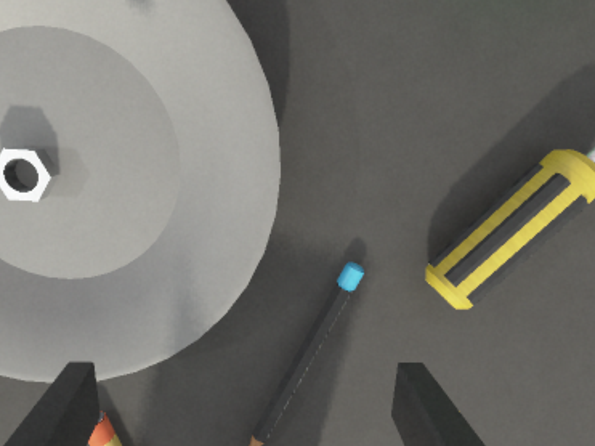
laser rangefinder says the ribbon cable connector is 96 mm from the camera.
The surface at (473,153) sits 175 mm from the camera.
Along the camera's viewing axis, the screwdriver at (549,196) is 159 mm out.
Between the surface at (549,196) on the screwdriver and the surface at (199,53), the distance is 118 mm.
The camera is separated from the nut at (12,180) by 150 mm.
